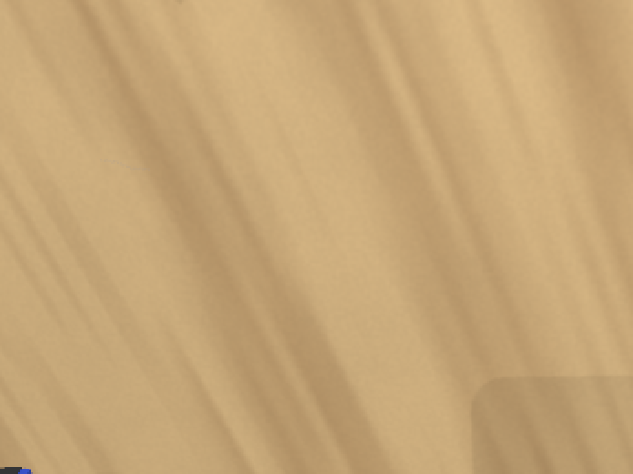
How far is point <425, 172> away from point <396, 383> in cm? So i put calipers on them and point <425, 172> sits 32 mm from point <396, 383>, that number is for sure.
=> 3.2 cm.
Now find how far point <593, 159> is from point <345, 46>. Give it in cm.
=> 3.5 cm.
